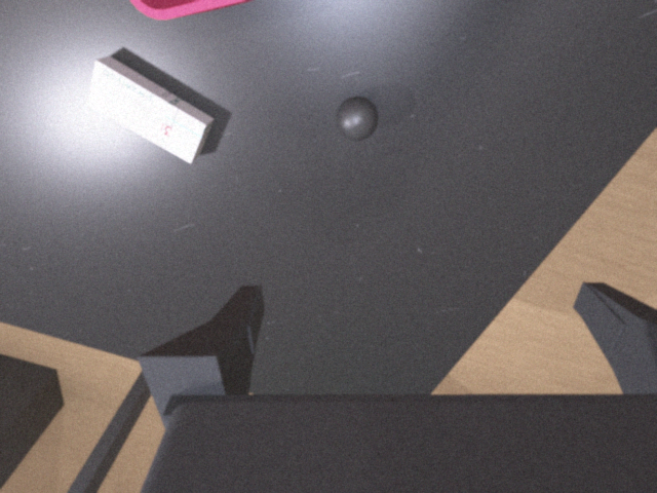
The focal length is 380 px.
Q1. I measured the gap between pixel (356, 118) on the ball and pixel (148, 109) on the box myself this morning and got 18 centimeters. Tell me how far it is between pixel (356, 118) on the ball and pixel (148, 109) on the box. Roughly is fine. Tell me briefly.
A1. That's given as 18 centimeters.

